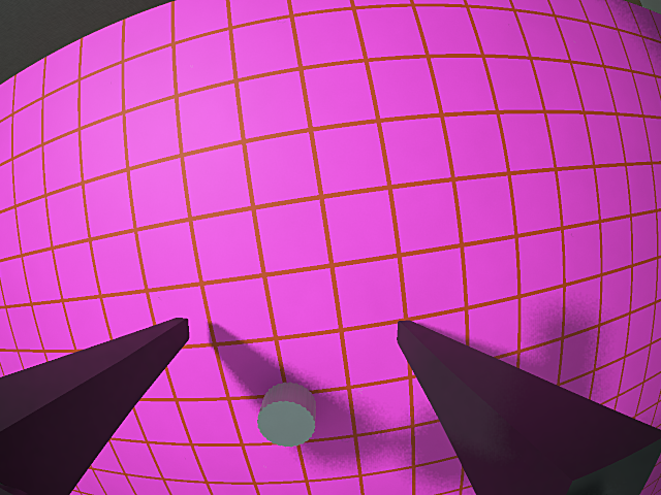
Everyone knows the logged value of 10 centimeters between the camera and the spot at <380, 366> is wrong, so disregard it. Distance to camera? 17.6 centimeters.
